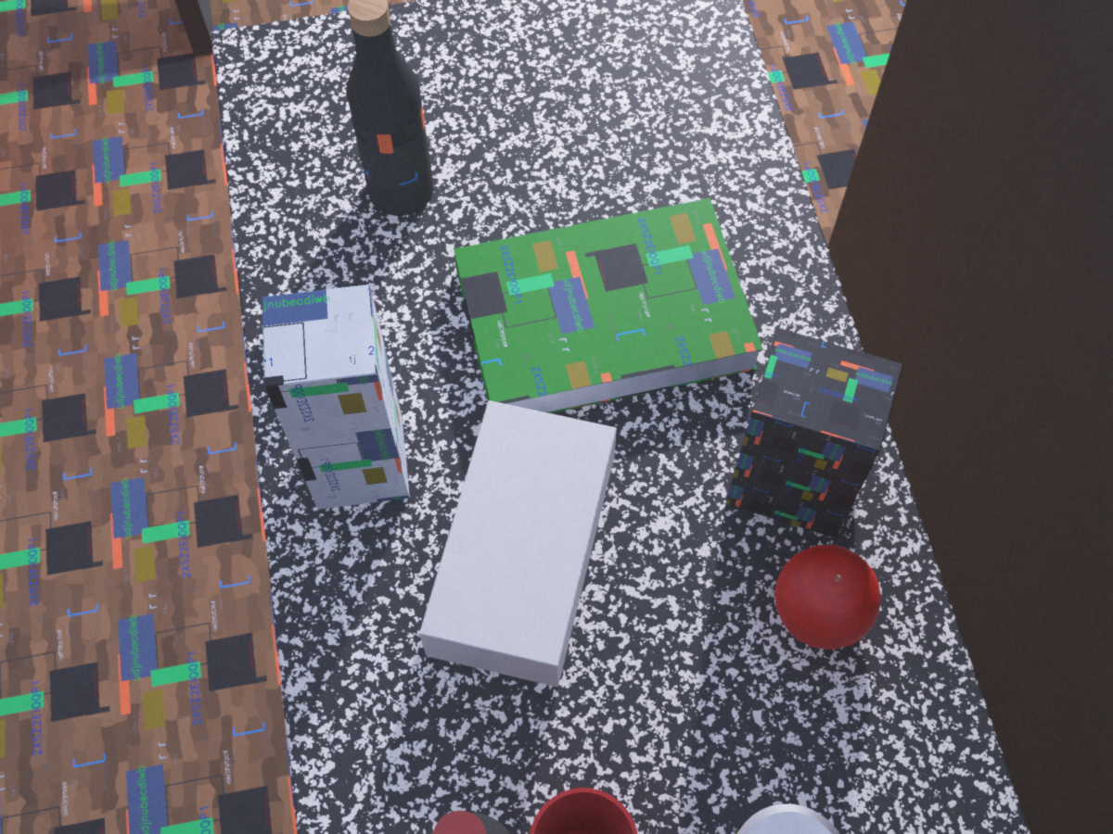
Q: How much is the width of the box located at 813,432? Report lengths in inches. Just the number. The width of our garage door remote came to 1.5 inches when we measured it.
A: 3.5
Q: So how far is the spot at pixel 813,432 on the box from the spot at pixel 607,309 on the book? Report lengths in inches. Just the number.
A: 10.1
